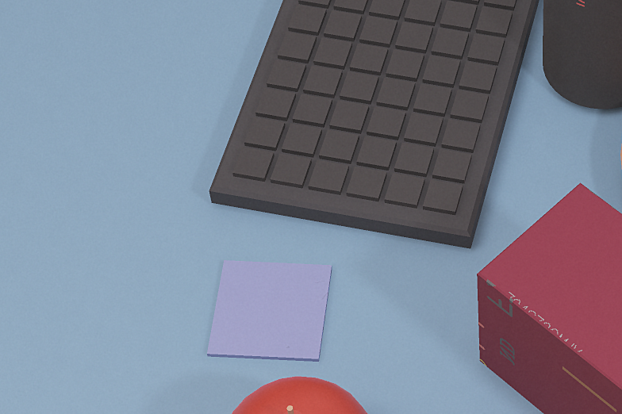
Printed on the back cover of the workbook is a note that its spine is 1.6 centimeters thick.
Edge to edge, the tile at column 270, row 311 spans 5.2 centimeters.
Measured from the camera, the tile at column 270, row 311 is 89.1 centimeters away.
